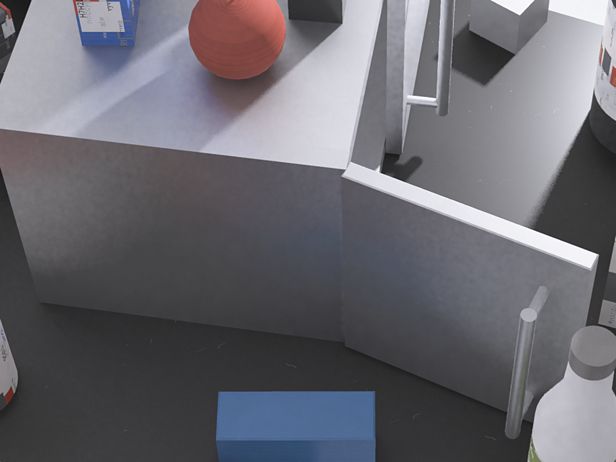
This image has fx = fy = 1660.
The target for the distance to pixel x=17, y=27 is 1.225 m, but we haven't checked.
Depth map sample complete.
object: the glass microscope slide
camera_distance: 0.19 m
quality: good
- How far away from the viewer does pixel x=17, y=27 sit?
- Approximately 1.527 m.
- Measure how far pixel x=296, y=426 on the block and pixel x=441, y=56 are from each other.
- approx 0.341 m
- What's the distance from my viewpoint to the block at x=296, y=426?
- I'd estimate 1.201 m.
